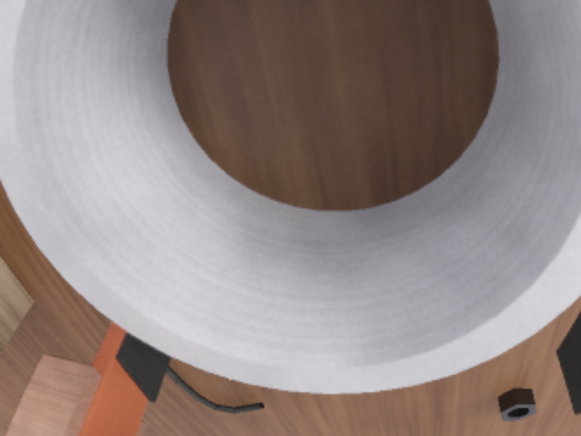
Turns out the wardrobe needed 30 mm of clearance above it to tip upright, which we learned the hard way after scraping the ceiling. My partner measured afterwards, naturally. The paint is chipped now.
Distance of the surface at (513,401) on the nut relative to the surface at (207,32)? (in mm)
Roughly 170 mm.
